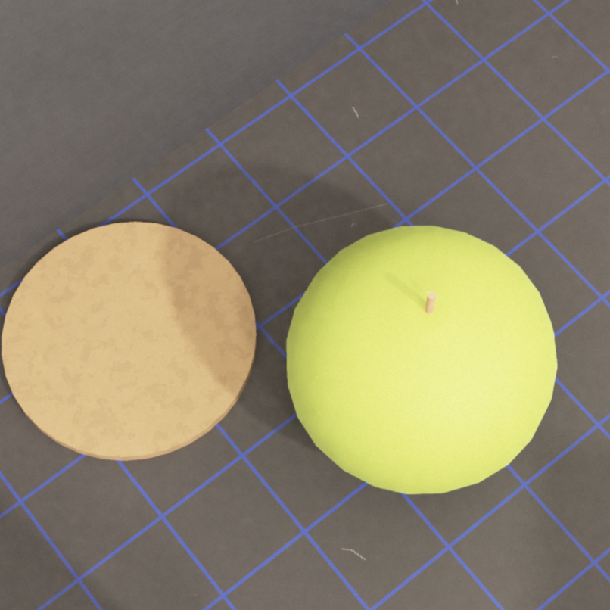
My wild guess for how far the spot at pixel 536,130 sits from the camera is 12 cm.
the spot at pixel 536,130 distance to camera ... 49.3 cm.
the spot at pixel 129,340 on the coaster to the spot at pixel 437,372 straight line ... 12.6 cm.
